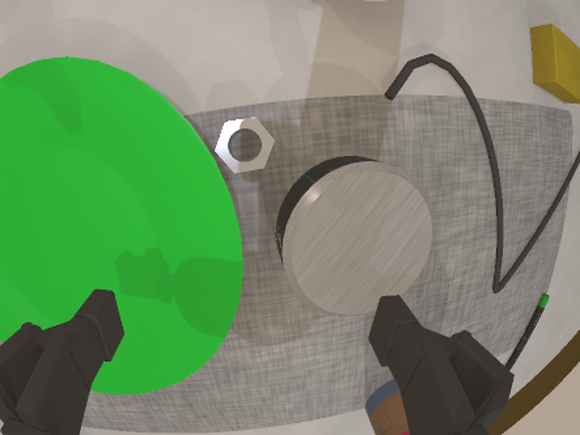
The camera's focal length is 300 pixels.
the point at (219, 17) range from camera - 0.13m
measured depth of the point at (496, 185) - 0.182m
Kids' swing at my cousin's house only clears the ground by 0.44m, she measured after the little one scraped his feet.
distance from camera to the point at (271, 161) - 0.157m
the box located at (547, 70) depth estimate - 0.15m
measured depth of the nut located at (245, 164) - 0.142m
